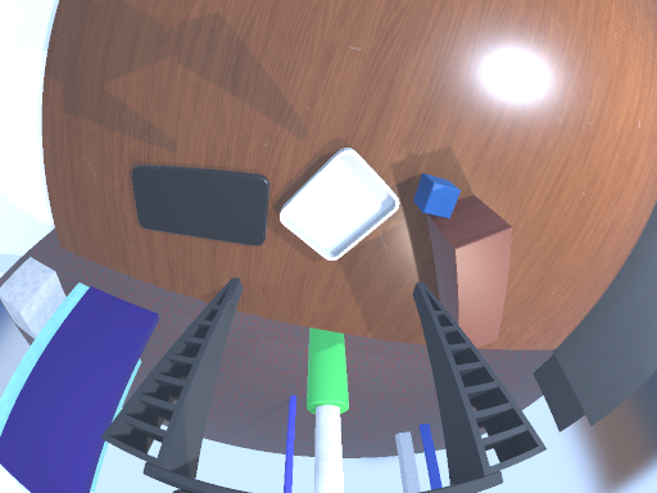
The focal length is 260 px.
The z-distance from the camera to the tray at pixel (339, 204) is 24.3 cm.
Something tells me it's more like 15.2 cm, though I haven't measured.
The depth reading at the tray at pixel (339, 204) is 24.3 cm.
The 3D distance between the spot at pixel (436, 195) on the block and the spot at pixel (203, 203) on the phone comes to 22.1 cm.
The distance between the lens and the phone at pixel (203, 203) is 23.2 cm.
